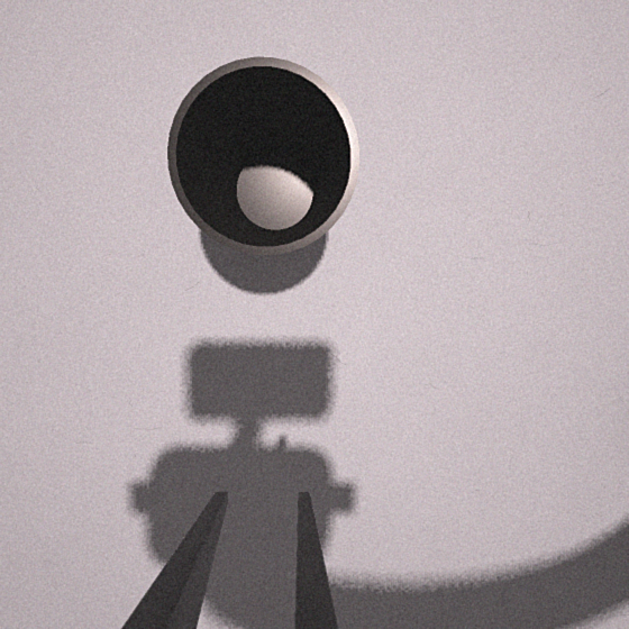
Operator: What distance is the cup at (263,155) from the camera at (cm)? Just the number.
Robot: 25.9
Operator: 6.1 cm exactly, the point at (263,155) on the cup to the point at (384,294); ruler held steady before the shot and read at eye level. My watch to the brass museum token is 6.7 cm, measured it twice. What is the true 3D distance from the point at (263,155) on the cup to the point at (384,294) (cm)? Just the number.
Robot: 6.1
